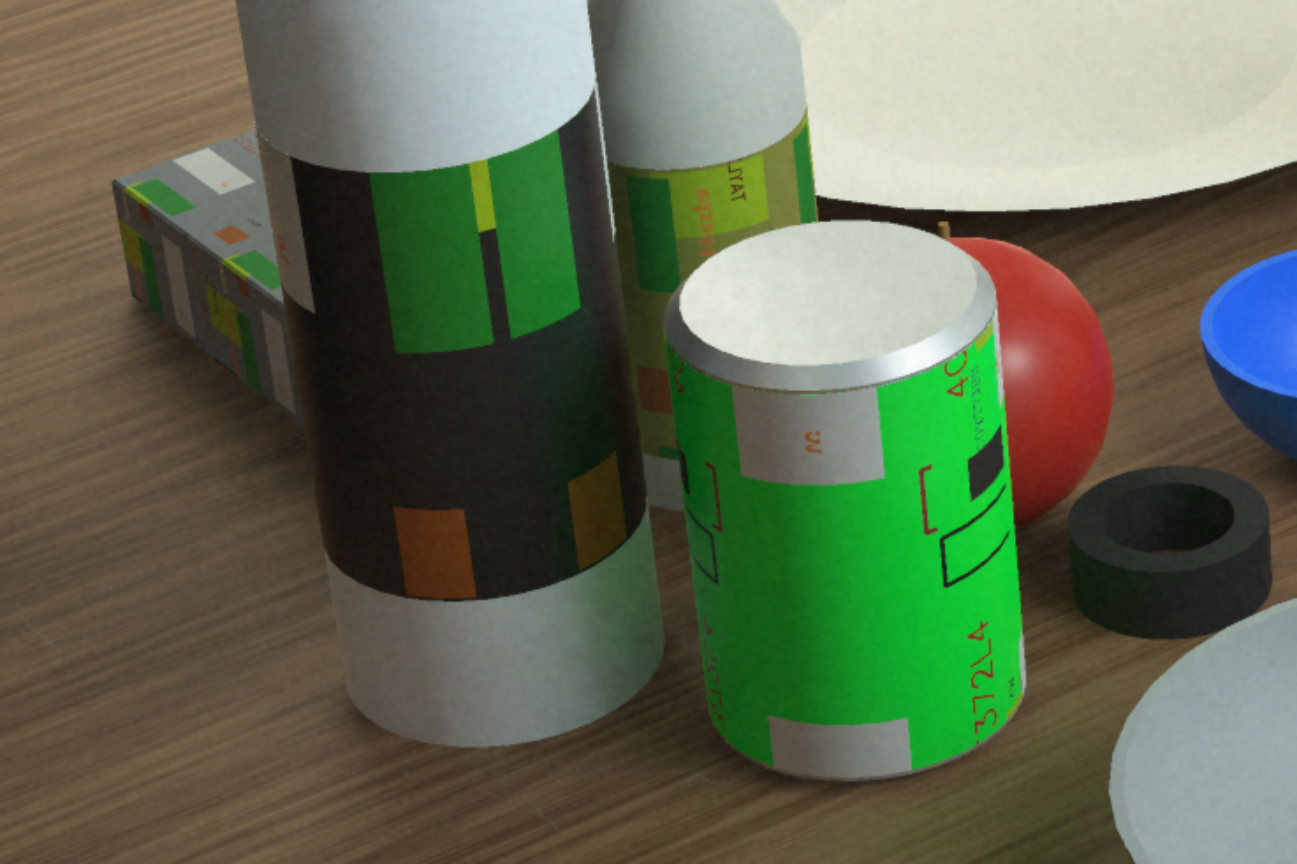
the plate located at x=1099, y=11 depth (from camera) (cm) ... 143.3
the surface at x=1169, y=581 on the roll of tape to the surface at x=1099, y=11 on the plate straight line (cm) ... 33.7
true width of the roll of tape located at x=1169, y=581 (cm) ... 4.7
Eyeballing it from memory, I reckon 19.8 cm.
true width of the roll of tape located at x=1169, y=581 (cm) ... 4.7
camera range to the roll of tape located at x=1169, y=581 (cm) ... 113.4
